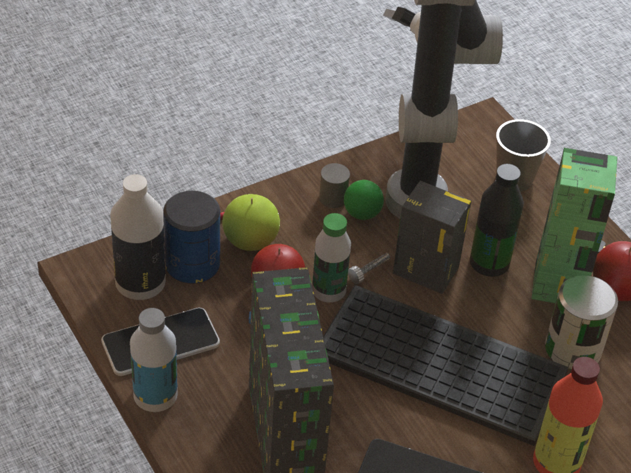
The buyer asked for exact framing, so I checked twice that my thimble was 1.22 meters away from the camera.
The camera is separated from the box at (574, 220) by 1.79 meters.
